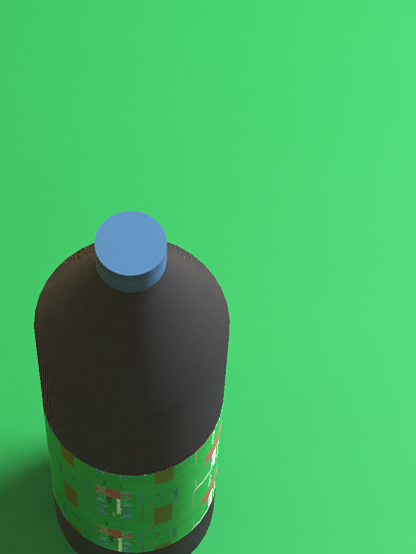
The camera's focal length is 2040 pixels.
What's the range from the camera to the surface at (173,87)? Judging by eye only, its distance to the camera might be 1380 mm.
1240 mm, roughly.
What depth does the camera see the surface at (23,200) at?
About 1203 mm.
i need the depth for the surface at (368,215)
Around 1205 mm.
